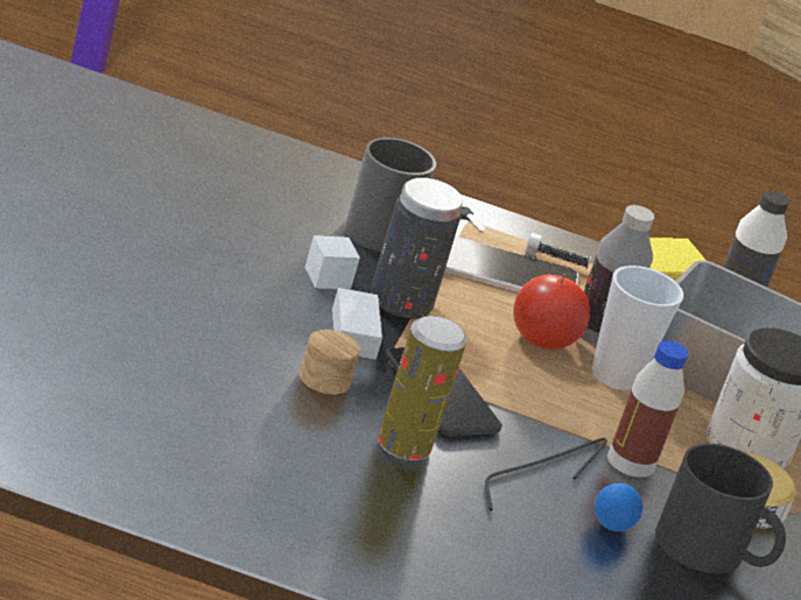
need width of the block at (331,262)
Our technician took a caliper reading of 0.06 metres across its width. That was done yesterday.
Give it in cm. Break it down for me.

Real span ≈ 6.0 cm (from the question)
So the width is 6.0 cm.
